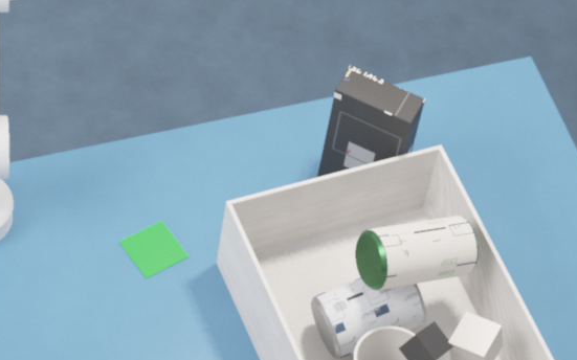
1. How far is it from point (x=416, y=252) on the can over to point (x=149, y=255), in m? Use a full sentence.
The direct distance between point (x=416, y=252) on the can and point (x=149, y=255) works out to 0.33 m.
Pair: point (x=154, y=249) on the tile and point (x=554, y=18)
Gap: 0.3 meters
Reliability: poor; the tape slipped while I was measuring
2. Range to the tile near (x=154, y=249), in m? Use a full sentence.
The tile near (x=154, y=249) sits 2.73 m from the camera.
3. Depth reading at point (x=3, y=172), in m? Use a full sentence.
The camera sees point (x=3, y=172) at a depth of 2.6 m.
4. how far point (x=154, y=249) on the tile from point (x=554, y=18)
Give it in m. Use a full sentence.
In the real scene, point (x=154, y=249) on the tile and point (x=554, y=18) are separated by 1.48 m, point to point.
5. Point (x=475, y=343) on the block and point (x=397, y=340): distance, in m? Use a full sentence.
Between point (x=475, y=343) on the block and point (x=397, y=340), the distance is 0.1 m.
